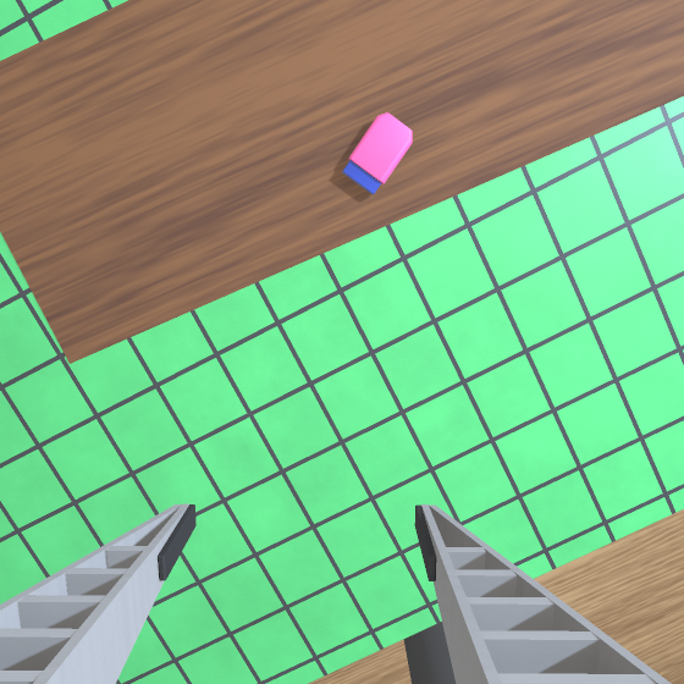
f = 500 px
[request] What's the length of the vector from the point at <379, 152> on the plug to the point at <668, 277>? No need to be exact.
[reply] 10 inches
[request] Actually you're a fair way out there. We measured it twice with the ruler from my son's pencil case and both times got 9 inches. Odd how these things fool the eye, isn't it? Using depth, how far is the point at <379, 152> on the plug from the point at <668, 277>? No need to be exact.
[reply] 9 inches
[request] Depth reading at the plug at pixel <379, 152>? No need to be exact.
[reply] 13 inches
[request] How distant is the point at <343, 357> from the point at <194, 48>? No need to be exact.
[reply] 9 inches
